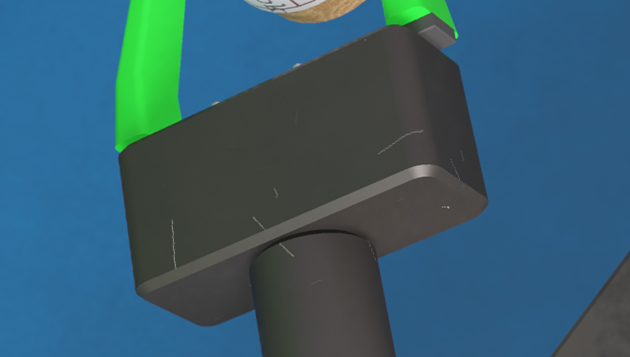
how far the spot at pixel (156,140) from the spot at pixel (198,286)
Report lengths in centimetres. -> about 5.5 cm
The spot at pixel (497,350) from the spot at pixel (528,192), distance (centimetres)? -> about 13.1 cm
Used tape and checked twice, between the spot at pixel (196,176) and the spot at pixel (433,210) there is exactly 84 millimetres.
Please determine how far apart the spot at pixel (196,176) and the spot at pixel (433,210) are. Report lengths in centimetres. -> 8.4 cm
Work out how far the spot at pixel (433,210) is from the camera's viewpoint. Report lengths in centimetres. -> about 74.3 cm
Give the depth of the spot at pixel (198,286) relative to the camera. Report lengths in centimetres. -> about 76.6 cm
